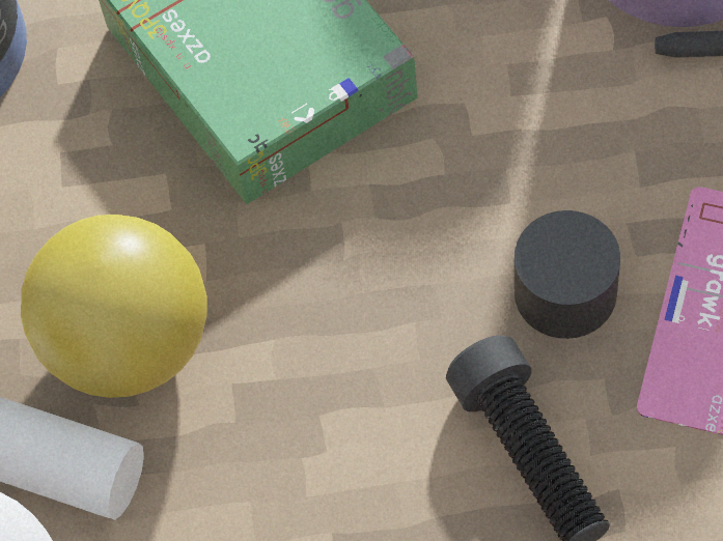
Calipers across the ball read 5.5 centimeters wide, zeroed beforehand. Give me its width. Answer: 5.5 centimeters.
